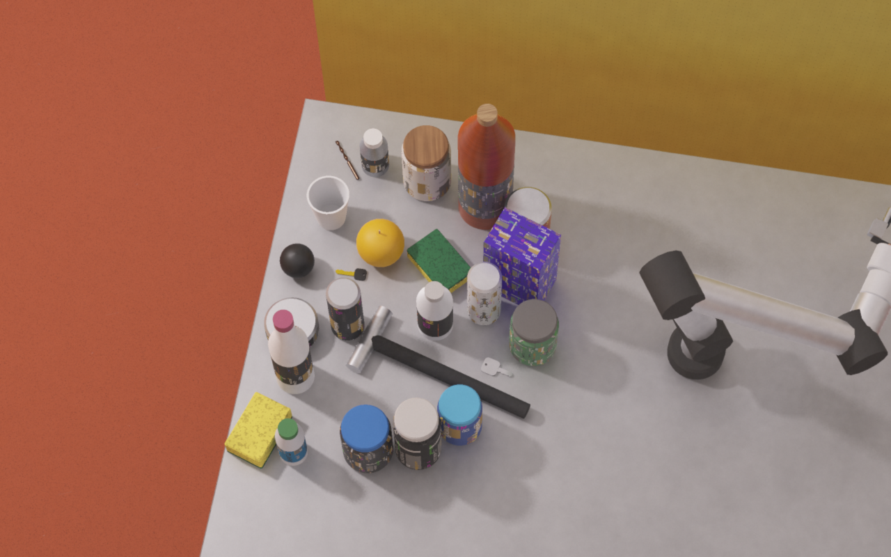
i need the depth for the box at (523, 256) 294 cm
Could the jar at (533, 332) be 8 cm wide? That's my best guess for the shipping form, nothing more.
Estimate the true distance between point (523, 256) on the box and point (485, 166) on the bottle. 15 cm
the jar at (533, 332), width 7 cm
